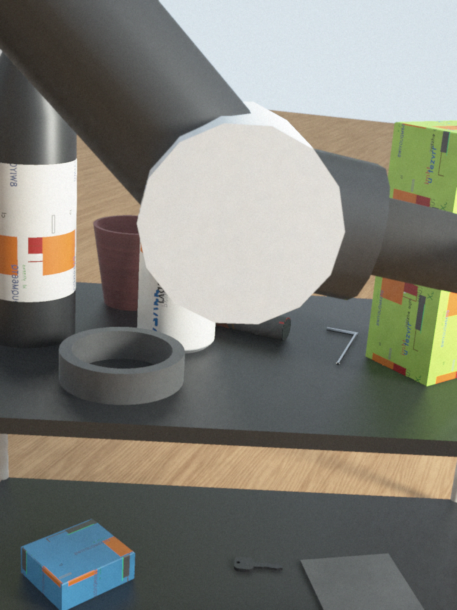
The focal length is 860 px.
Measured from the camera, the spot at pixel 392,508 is 937 millimeters away.
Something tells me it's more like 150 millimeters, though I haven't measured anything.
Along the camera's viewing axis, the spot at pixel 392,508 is 937 millimeters out.
